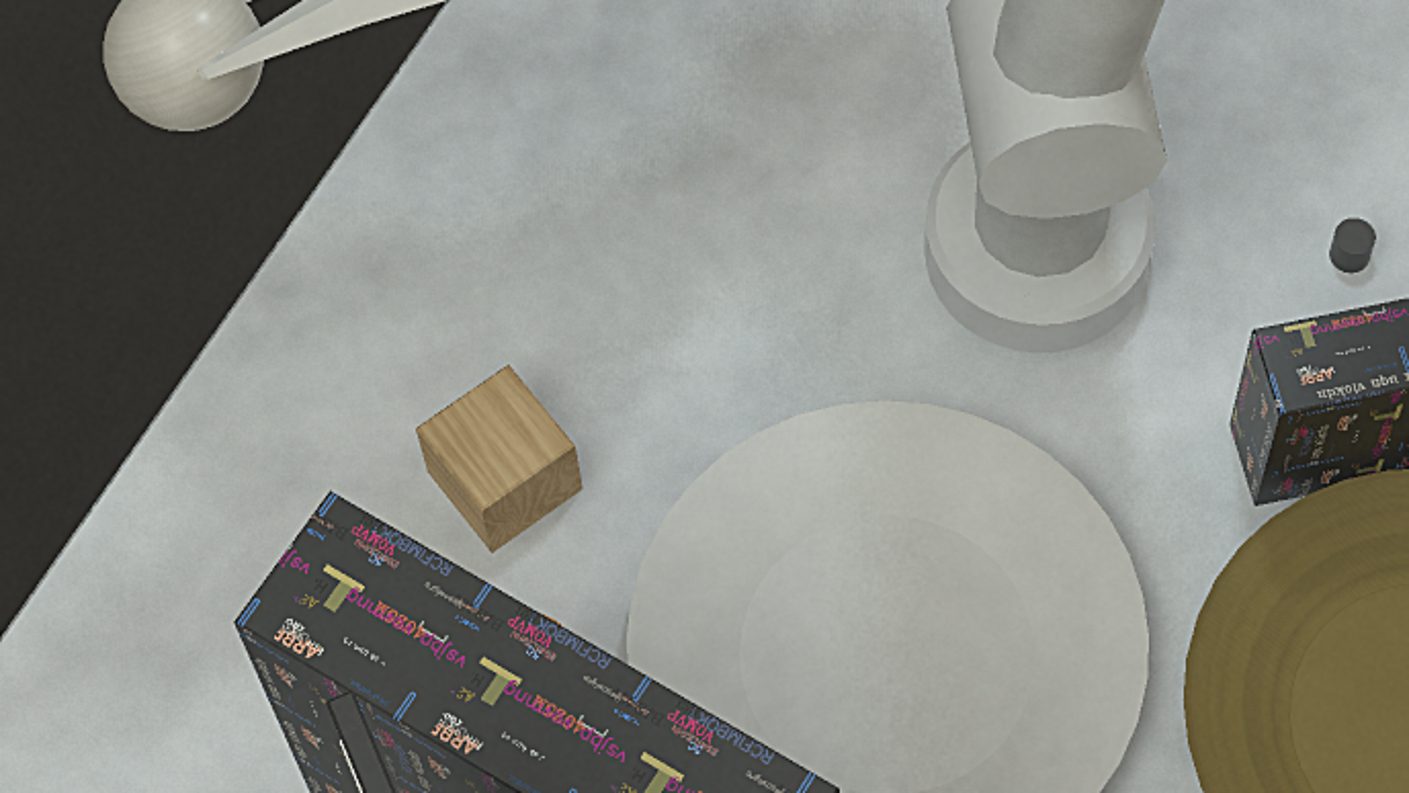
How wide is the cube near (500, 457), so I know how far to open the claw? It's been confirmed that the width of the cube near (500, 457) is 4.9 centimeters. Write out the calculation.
Real size ~ 4.9 cm, as given
Answer: 4.9 cm
